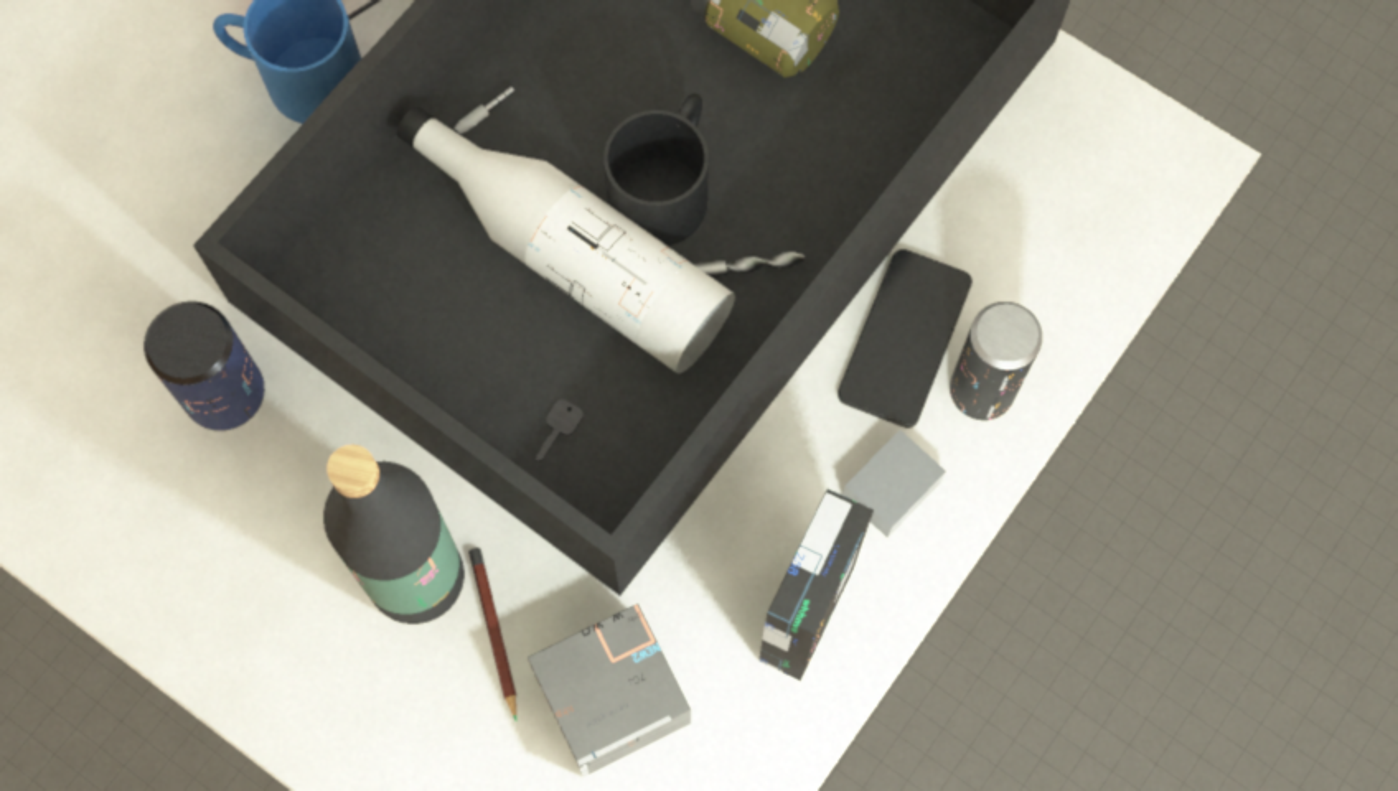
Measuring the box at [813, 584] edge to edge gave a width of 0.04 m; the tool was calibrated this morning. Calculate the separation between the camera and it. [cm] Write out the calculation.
Real size = 4.0 cm (from the question)
Edge pixels: (786, 571), (840, 597)
Apparent size = sqrt((840 - 786)^2 + (597 - 571)^2) = 60 px
Focal length ≈ 1960 px
Distance = focal length * real size / apparent size = 1960 * 4.0 / 60 = 130.7 cm
